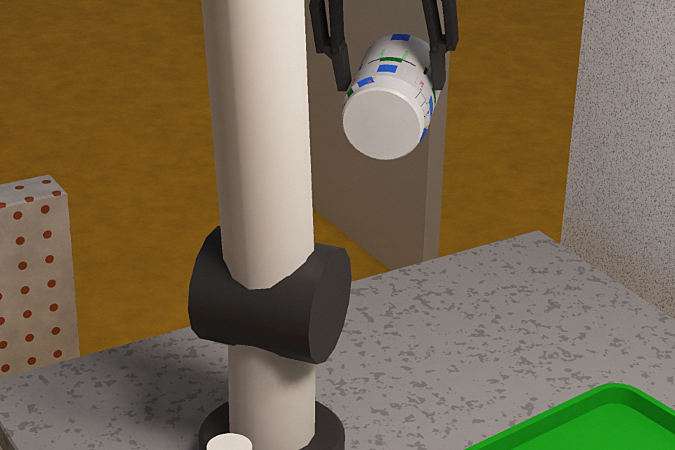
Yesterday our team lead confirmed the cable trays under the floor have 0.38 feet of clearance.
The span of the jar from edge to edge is 0.3 feet.
